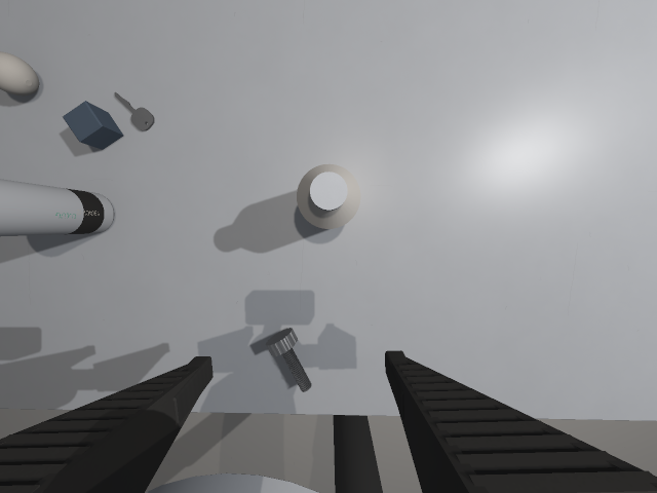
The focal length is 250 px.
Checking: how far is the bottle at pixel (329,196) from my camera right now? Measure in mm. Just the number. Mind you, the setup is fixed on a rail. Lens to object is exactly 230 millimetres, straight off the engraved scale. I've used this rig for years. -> 230
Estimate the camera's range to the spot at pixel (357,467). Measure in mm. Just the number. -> 549
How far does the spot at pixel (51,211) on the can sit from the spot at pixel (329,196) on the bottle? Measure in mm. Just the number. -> 324
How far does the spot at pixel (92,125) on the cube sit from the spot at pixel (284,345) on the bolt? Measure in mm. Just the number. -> 388
